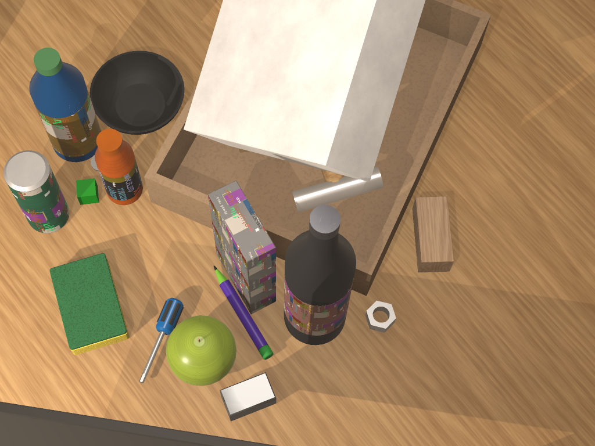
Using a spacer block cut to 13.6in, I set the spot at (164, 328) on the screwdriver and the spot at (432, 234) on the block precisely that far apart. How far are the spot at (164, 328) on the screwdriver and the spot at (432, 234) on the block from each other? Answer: 13.6in
